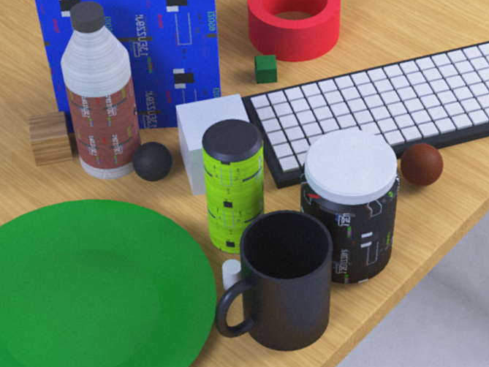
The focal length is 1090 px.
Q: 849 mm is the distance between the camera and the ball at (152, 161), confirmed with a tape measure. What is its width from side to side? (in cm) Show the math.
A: Distance: about 84.9 cm (your figure)
Edges: (132, 161), (172, 161)
Apparent size = 172 - 132 = 40 px
Physical size = distance * apparent size / focal length = 84.9 * 40 / 1090 = 3.1 cm
